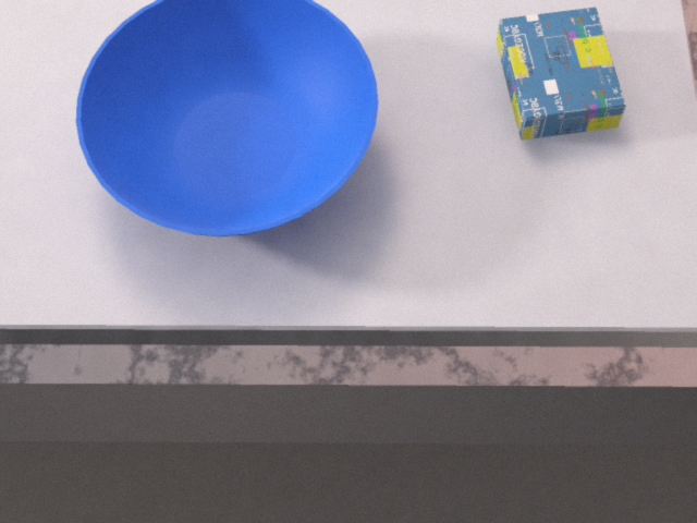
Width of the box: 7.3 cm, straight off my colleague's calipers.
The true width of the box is 7.3 cm.
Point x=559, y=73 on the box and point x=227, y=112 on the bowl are 23.1 cm apart.
